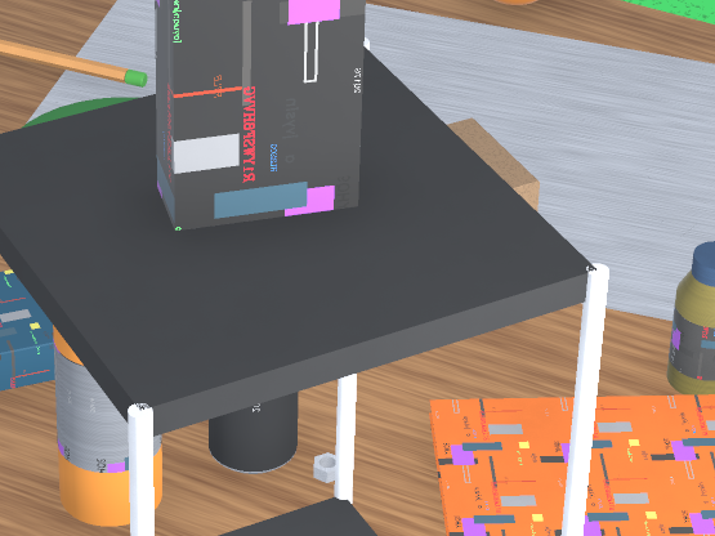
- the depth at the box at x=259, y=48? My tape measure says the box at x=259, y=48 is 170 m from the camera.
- I think there's been a mix-up: it looks like 1.24 m, not 170 m.
